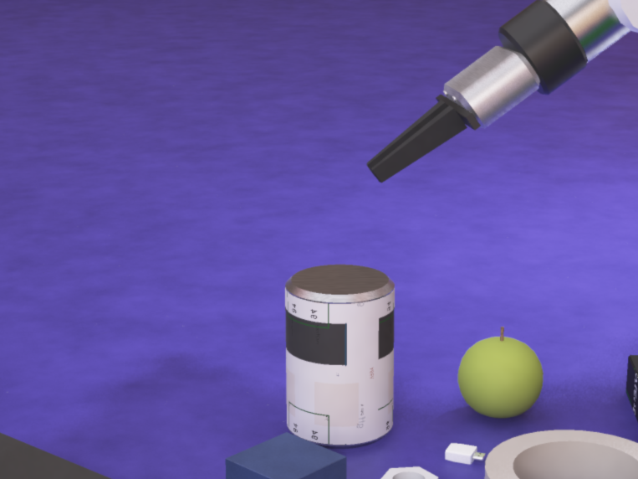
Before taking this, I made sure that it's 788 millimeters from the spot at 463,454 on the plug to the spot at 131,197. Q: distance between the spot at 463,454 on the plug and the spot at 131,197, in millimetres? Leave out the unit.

788

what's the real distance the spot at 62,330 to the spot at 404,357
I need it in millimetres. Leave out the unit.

300

